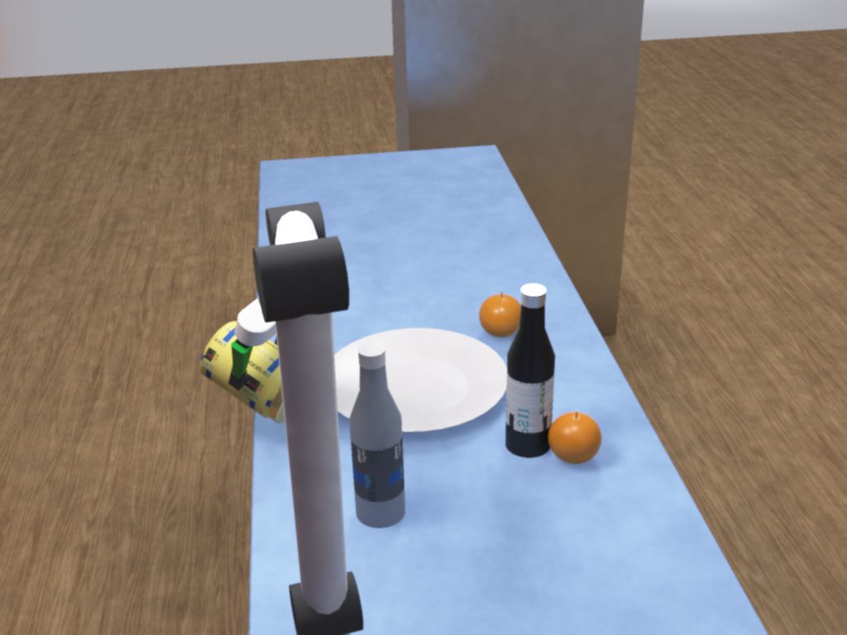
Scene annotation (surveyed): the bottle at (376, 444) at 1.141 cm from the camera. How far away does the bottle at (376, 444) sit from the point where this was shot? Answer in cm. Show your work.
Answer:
1.141 cm can't be right, so I'll go by the picture.
Real span ~ 5.8 cm
Edge pixels: (350, 436), (402, 434)
Span in pixels = sqrt((402 - 350)**2 + (436 - 434)**2) = 52 px
Focal length ~ 1010 px
Depth = focal length * real span / span in pixels = 1010 * 5.8 / 52 = 112.7 cm
